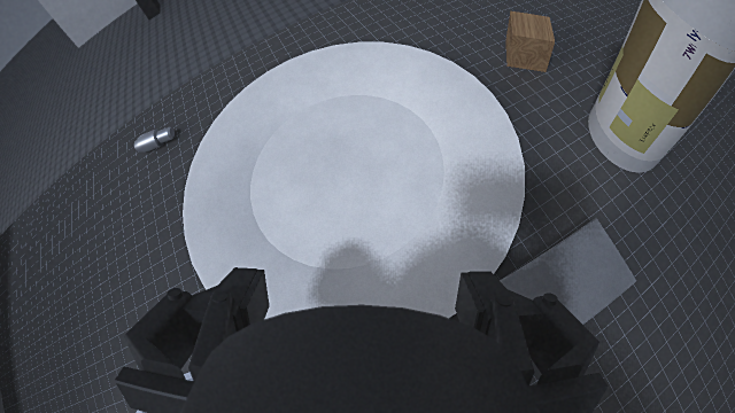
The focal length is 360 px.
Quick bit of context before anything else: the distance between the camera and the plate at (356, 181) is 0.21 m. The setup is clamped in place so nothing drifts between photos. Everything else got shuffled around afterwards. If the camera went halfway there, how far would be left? 0.105 m
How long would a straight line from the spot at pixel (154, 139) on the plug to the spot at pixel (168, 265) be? around 0.107 m
